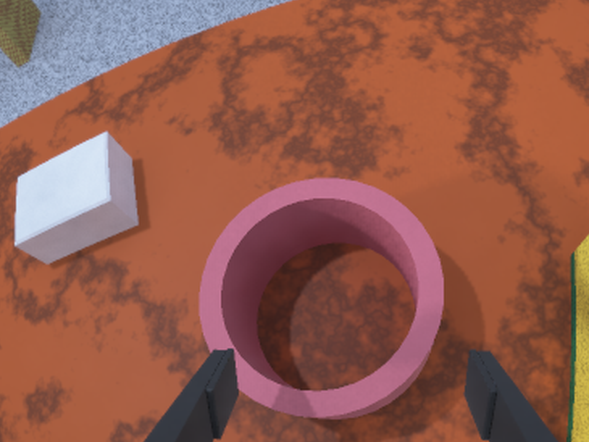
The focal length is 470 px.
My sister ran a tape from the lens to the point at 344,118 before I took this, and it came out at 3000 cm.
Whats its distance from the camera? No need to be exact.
Roughly 26 cm. The 3000 cm figure must have the wrong number or unit.
